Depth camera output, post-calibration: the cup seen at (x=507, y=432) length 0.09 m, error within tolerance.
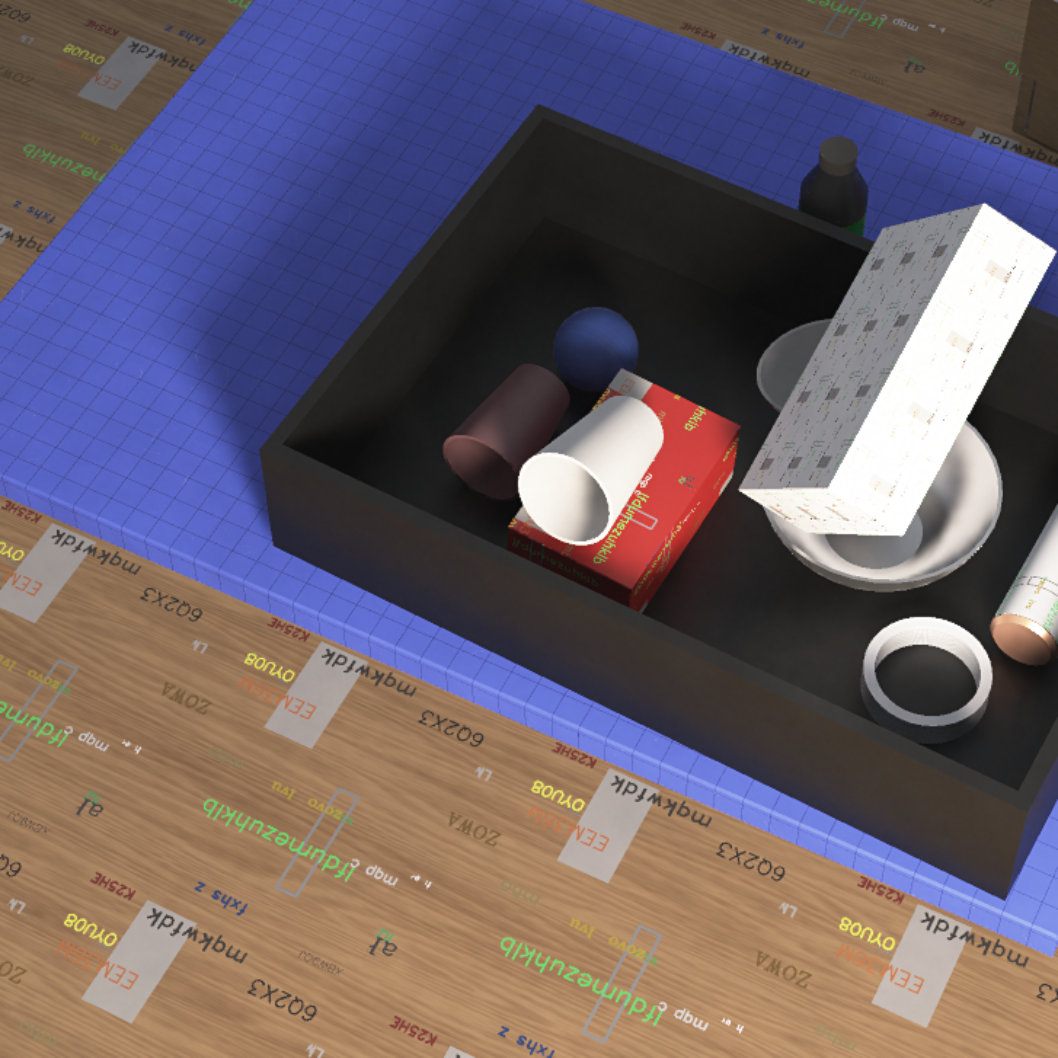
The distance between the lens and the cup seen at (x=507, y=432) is 1.74 m.
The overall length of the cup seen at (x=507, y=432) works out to 0.09 m.
